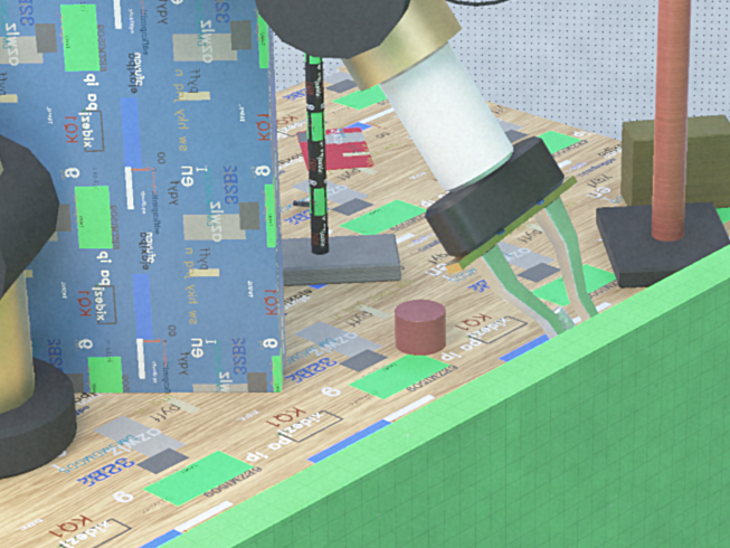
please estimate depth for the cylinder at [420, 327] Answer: 174.6 cm
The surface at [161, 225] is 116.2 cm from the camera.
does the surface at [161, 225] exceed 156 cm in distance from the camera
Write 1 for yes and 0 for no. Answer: 0
